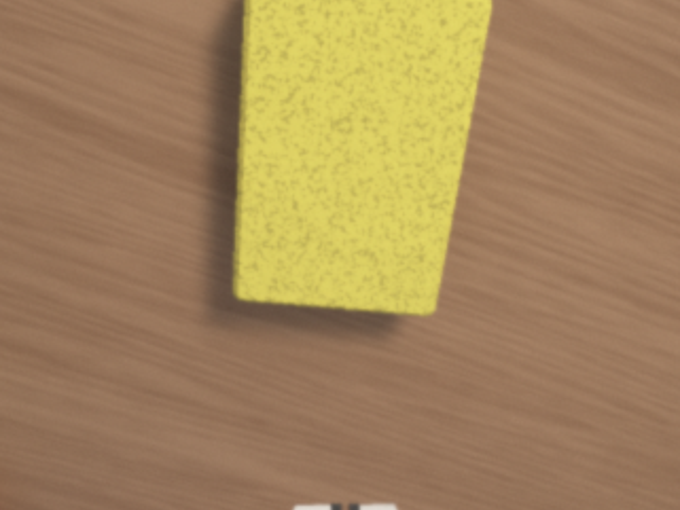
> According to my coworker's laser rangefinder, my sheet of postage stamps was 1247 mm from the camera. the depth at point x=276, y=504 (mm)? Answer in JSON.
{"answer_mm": 382}
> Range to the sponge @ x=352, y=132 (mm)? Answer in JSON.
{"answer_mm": 275}
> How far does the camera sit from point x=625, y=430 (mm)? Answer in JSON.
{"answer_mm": 363}
